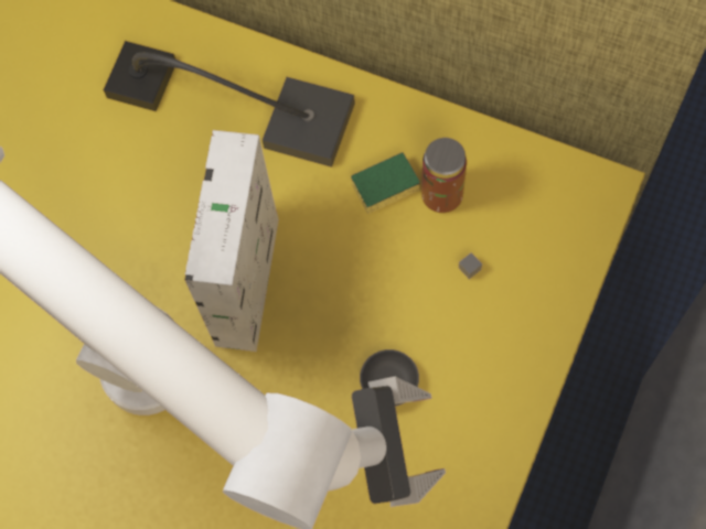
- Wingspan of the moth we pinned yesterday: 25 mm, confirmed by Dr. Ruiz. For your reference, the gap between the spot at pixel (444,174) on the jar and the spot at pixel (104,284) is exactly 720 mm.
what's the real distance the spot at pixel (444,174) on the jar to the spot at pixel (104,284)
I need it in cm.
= 72
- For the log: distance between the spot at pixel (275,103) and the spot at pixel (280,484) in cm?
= 86.9
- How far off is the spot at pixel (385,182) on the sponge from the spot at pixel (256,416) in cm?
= 79.8
